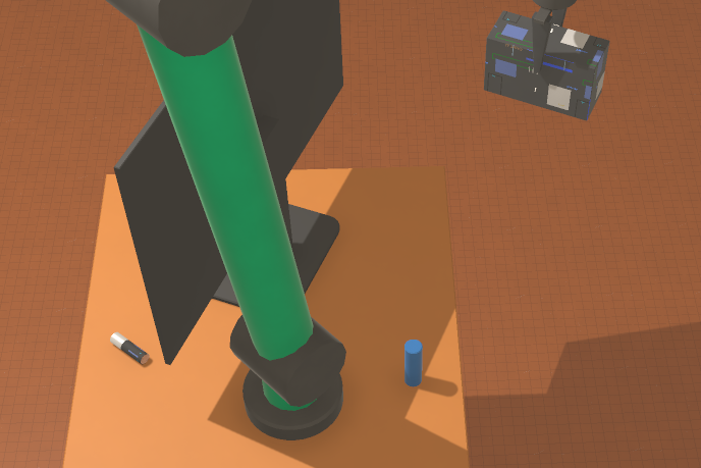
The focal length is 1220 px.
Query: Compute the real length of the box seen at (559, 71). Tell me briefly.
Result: 0.17 m.
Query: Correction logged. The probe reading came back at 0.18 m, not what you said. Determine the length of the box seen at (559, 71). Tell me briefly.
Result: 0.18 m, as you mentioned.
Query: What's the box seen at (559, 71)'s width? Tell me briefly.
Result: 0.12 m
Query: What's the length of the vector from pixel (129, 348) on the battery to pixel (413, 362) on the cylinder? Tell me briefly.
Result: It comes to 0.45 m.
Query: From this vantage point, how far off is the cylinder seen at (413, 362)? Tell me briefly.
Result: It's 1.85 m away.
